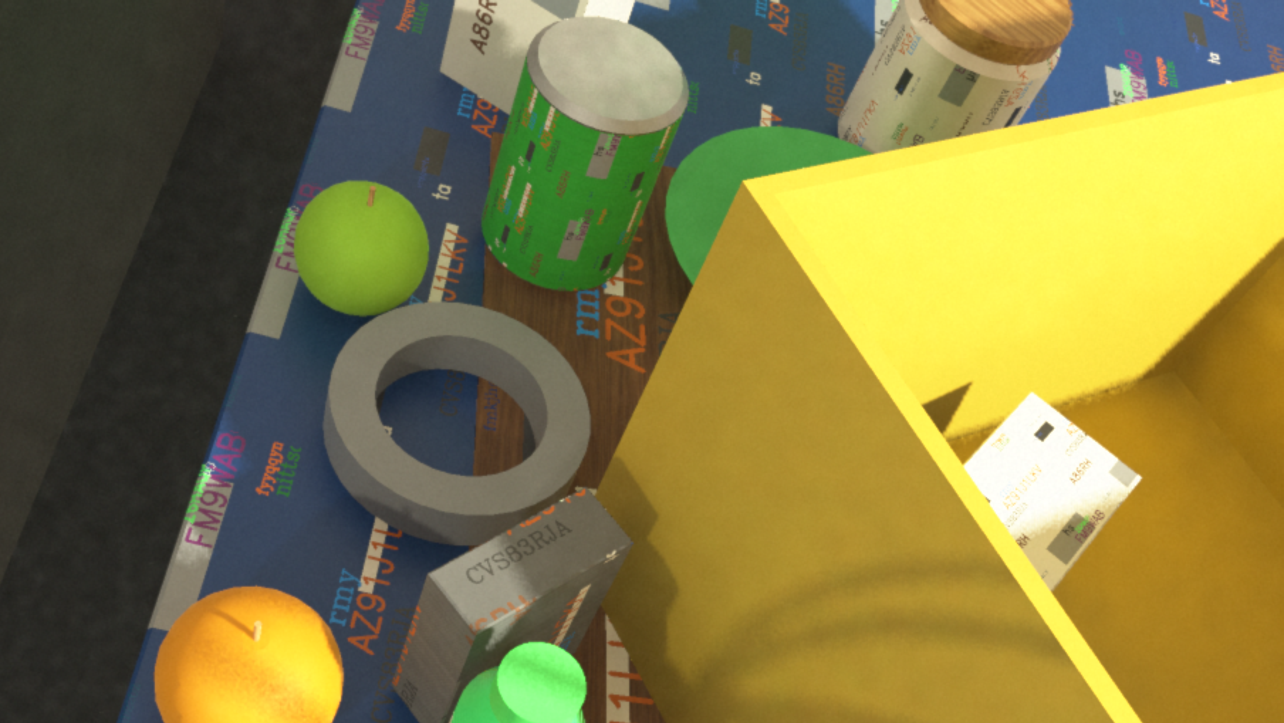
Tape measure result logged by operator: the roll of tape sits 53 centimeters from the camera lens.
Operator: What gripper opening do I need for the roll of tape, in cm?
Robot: 8.9 cm
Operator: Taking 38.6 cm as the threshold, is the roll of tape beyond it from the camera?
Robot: yes
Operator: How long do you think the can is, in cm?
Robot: 10 cm.
